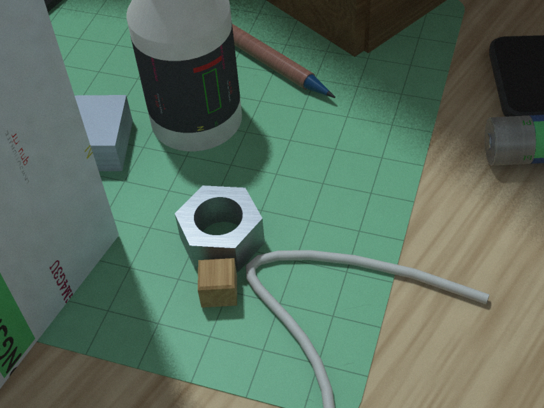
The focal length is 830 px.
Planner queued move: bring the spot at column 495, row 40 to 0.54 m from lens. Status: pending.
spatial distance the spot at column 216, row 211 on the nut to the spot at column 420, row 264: 0.11 m.
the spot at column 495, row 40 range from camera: 0.5 m.
